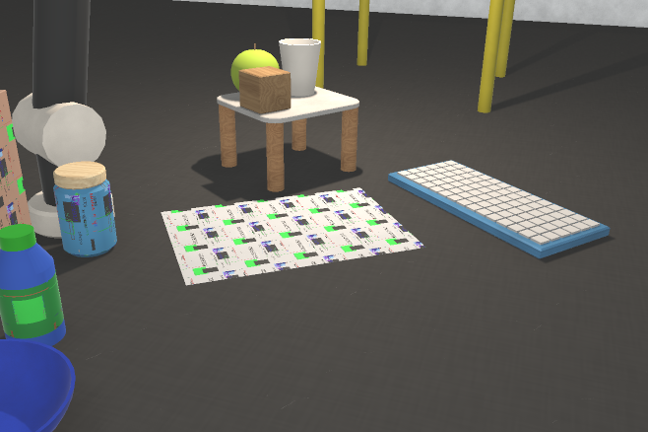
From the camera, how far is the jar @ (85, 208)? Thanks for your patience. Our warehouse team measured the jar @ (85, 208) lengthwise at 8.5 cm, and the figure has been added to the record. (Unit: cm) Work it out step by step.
Actual size: about 8.5 cm (as stated)
Edges: (77, 162), (93, 256)
Size in the image = sqrt((93 - 77)^2 + (256 - 162)^2) = 95 px
Focal length: about 650 px
Depth = focal length * actual size / size in the image = 650 * 8.5 / 95 = 58.2 cm
